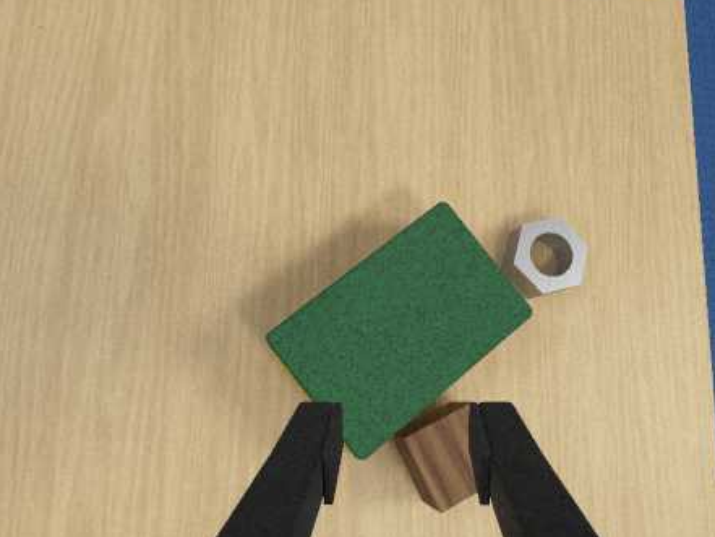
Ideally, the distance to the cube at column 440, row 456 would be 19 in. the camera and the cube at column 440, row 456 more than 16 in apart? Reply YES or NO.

NO.

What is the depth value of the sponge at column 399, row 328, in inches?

10 in.

